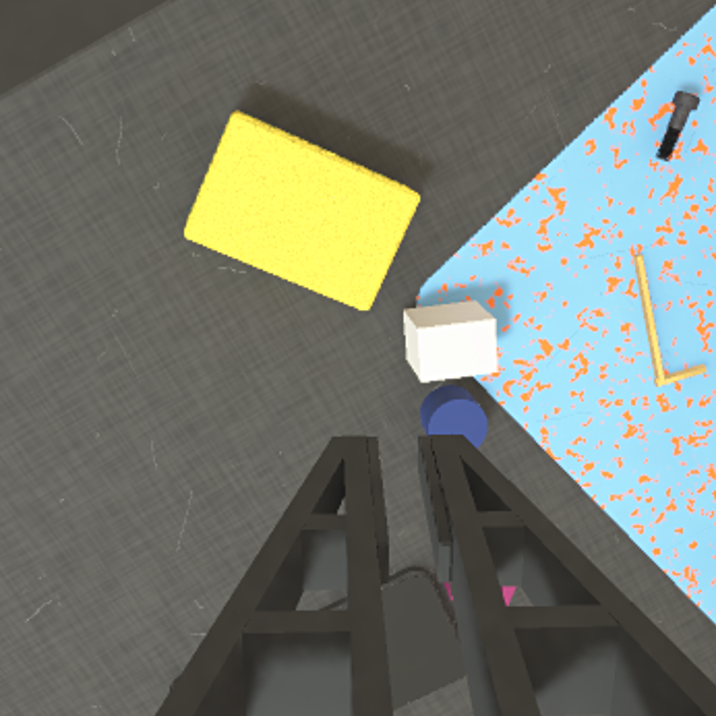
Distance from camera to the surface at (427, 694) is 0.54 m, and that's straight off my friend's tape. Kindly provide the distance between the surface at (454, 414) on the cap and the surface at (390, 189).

0.12 m

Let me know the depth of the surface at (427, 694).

0.54 m

